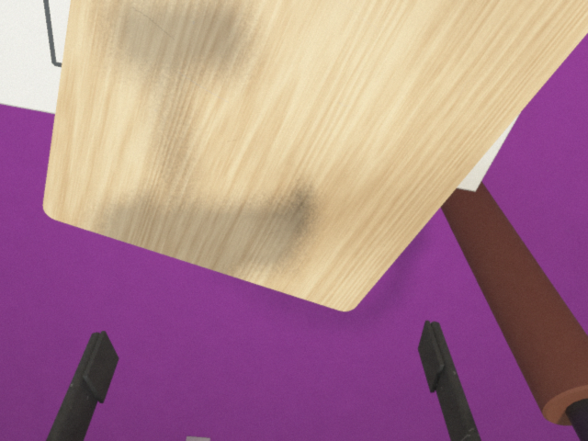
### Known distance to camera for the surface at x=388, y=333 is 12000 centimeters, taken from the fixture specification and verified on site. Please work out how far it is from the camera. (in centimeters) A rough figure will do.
About 180 centimeters, going by the photo. Is 12000 centimeters a typo?

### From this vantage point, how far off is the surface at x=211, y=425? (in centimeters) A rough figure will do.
228 centimeters

